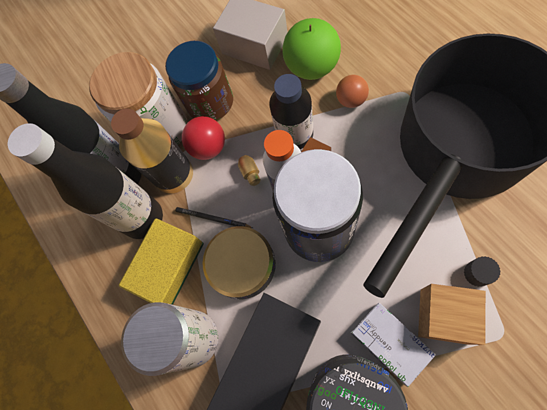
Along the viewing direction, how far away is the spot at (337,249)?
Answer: 45.9 cm
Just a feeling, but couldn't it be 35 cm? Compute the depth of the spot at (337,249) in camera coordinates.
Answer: 45.9 cm
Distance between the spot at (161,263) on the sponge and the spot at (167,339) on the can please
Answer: 12.8 cm
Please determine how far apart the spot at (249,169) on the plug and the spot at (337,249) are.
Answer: 16 cm
